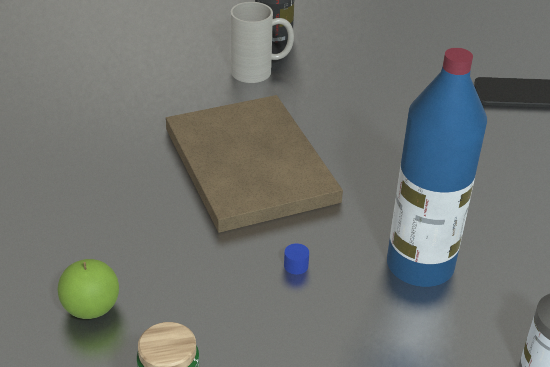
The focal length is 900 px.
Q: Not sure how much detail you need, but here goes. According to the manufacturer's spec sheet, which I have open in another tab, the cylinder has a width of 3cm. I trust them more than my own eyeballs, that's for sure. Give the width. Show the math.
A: Actual size ≈ 3.0 cm (given)
So the width is 3.0 cm.
